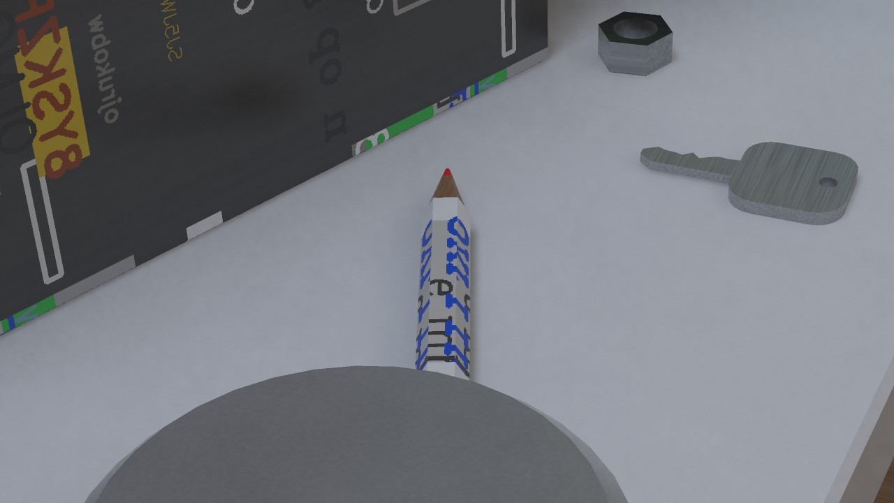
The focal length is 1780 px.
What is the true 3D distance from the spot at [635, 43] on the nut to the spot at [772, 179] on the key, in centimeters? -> About 6 cm apart.
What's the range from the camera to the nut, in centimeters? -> Around 42.7 cm.
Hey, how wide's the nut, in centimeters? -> It's about 1.8 cm across.
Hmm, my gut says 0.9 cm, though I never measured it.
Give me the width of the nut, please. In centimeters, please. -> It's about 1.8 cm across.
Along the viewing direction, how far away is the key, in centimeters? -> It's 38.6 cm away.
